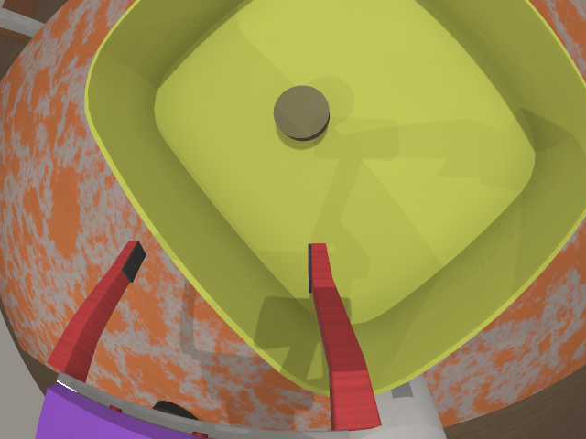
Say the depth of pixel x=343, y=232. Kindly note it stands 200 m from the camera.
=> Roughly 205 millimetres. The 200 m figure must have the wrong number or unit.
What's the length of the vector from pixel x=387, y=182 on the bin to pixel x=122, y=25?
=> 243 millimetres
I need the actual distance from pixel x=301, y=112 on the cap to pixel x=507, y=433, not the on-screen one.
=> 2211 millimetres
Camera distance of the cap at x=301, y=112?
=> 179 millimetres
